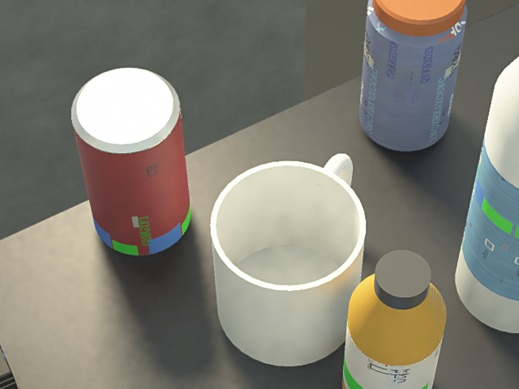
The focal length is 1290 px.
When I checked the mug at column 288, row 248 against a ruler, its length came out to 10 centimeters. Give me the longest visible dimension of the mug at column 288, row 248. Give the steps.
Real span ≈ 10.0 cm (from the question)
Answer: 10.0 cm
